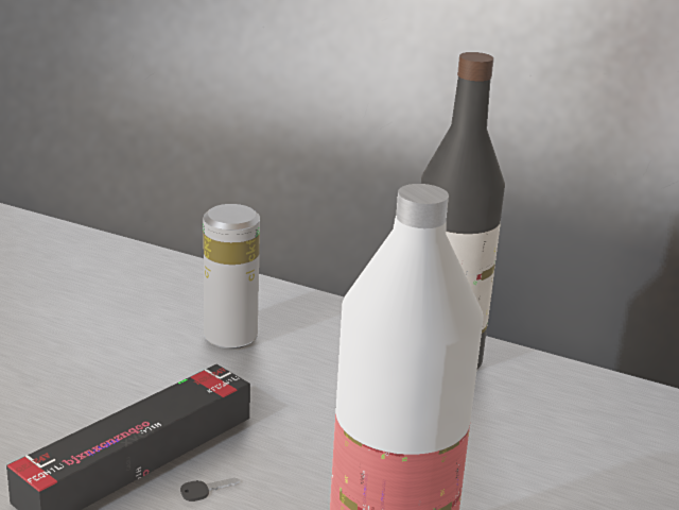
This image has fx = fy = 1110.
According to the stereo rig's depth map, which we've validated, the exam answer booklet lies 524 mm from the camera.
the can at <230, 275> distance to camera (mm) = 1045
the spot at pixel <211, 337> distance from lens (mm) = 1081
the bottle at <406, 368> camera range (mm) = 661
